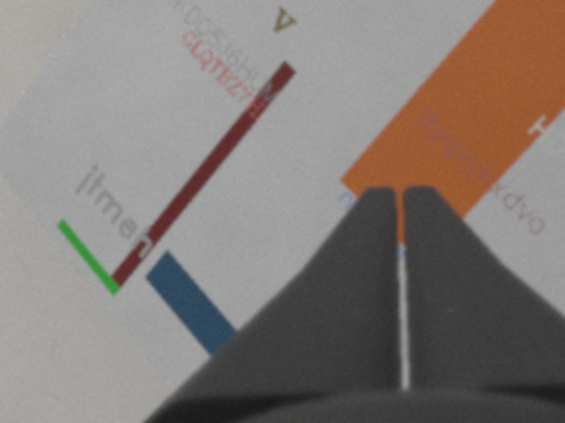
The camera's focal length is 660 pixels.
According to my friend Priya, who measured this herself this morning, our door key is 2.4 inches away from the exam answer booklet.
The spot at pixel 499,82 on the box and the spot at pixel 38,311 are 7.5 inches apart.
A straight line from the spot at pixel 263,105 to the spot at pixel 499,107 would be 2.4 inches long.
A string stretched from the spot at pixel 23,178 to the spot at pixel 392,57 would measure 4.6 inches.
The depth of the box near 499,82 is 5.6 inches.
